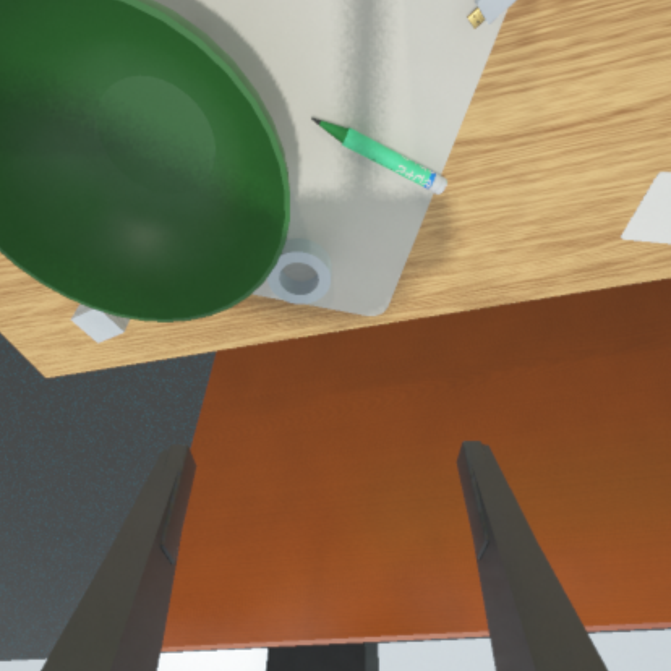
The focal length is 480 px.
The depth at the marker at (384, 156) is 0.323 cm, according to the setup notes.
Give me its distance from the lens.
That 0.323 cm doesn't fit this picture. I'd estimate 0.323 m.

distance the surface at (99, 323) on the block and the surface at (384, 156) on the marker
0.269 m

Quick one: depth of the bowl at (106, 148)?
0.33 m

